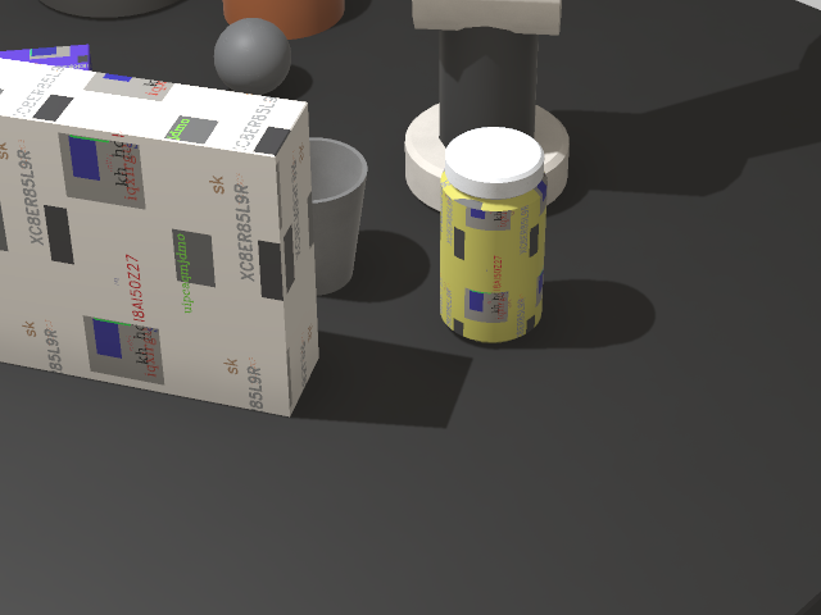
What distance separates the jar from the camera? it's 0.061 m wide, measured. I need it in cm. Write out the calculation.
Physical size = 6.1 cm (your figure)
Opposite edges: (440, 235), (544, 235)
Apparent size = 544 - 440 = 104 px
Focal length ≈ 1870 px
Distance from the camera = focal length · physical size / apparent size = 1870 · 6.1 / 104 = 109.7 cm
